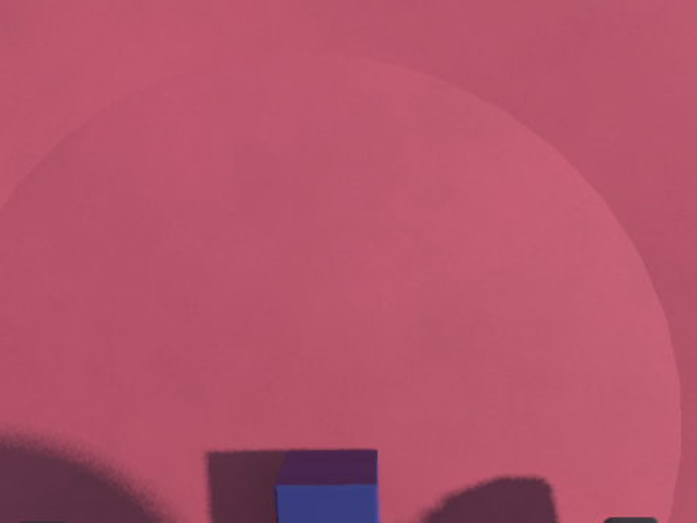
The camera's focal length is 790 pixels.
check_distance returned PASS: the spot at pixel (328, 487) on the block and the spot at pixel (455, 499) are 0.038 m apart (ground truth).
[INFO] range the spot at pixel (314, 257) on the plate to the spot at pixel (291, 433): 0.043 m
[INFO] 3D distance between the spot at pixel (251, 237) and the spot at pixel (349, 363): 0.038 m
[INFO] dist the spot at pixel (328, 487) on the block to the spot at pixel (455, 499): 0.038 m
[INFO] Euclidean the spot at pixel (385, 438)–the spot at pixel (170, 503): 0.056 m
